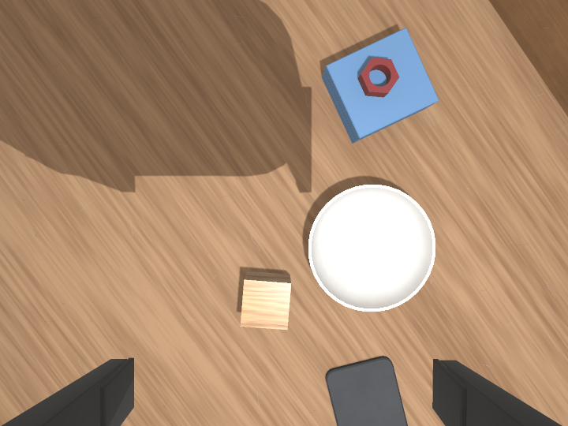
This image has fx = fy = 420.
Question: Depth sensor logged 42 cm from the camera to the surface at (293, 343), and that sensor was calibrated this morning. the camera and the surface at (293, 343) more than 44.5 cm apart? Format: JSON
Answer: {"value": false}

